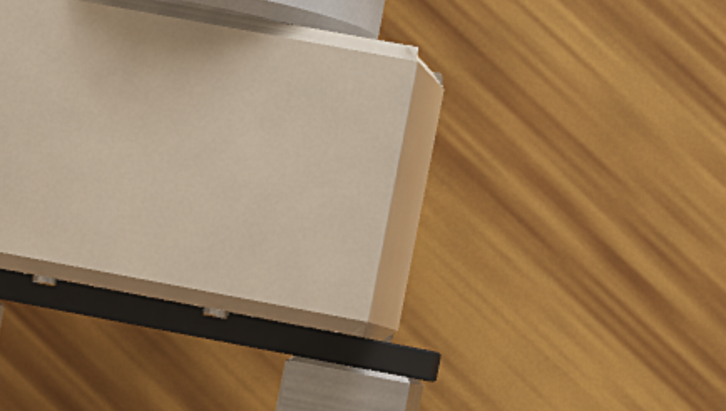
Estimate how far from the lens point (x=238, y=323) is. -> The depth is 649 mm.
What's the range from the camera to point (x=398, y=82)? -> Maybe 629 mm.
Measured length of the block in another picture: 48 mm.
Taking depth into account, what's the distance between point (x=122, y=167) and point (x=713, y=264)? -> It comes to 214 mm.
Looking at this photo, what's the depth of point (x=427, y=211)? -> About 805 mm.
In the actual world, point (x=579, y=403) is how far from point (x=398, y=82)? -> approx 188 mm
